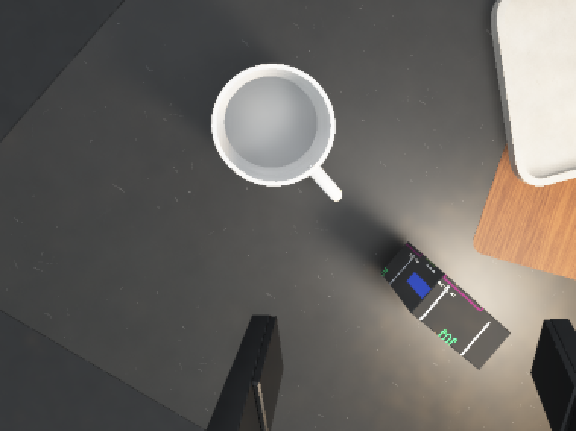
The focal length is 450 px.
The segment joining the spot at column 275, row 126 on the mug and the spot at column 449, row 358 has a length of 29.1cm.
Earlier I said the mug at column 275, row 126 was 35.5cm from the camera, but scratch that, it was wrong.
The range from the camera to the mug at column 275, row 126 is 38.4cm.
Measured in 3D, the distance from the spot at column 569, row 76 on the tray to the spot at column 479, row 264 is 20.5cm.
